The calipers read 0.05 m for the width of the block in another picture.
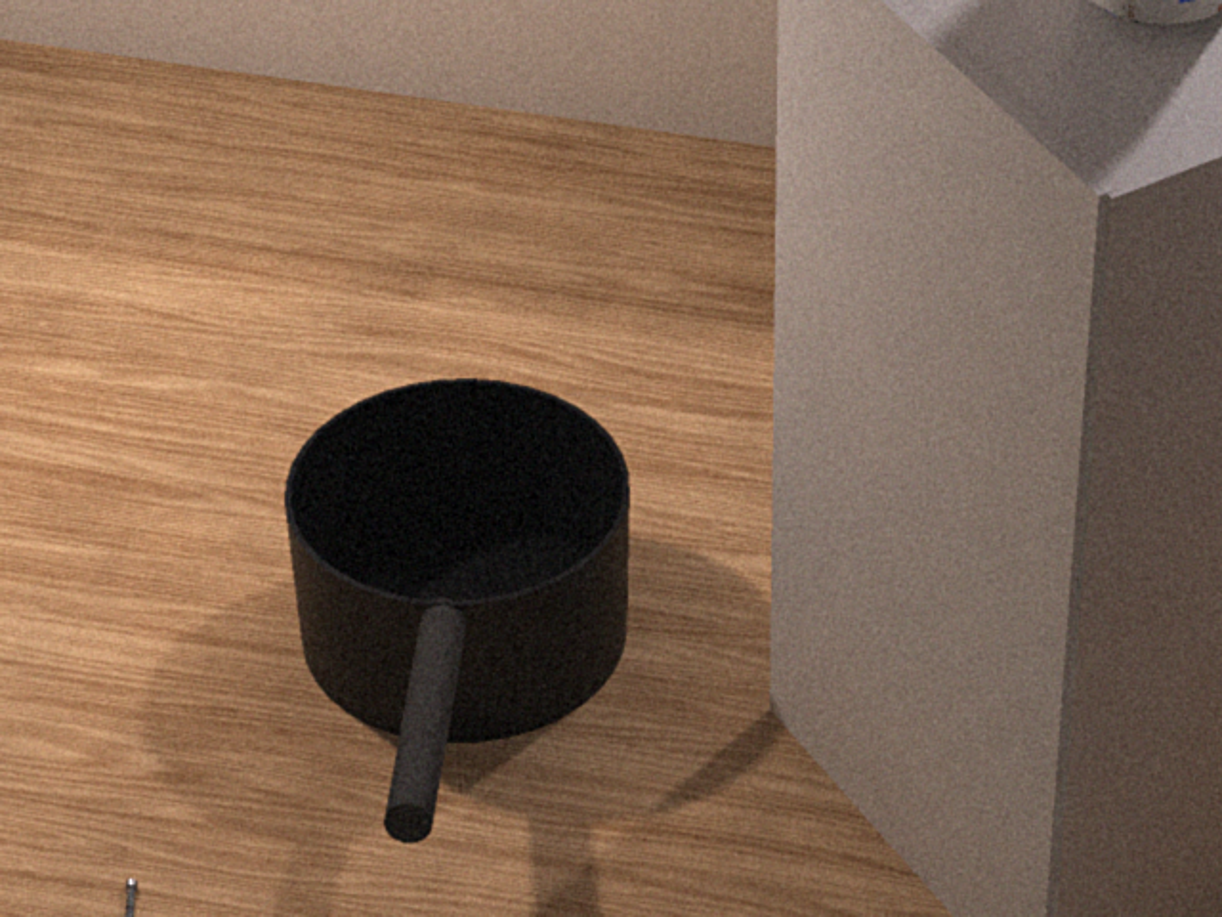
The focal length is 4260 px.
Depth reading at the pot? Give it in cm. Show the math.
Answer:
True size: about 16.2 cm
Edge pixels: (301, 626), (627, 586)
Size in pixels = sqrt((627 - 301)^2 + (626 - 586)^2) = 328 px
Distance from the camera = focal length * true size / size in pixels = 4260 * 16.2 / 328 = 210.4 cm
